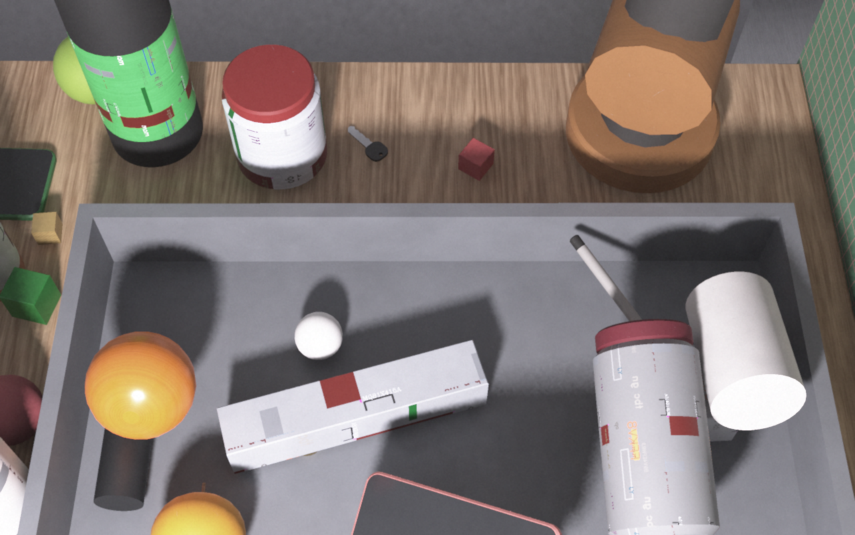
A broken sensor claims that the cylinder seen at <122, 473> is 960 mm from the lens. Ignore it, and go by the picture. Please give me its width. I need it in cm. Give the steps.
Distance ≈ 85.3 cm
Endpoints: (99, 467), (147, 475)
Apparent size = √((147 - 99)² + (475 - 467)²) = 49 px
Focal length ≈ 1110 px
Physical size = distance × apparent size / focal length = 85.3 × 49 / 1110 = 3.8 cm
